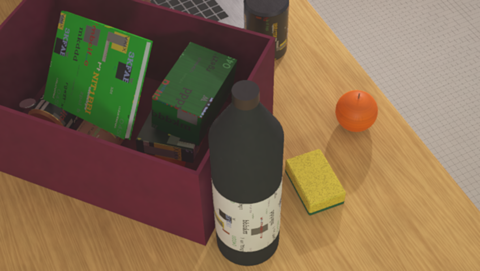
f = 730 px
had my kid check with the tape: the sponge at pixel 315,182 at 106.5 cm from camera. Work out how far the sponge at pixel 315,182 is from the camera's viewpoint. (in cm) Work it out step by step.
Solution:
Depth: about 106.5 cm (as stated)
There's nothing to calculate: the depth is 106.5 cm.
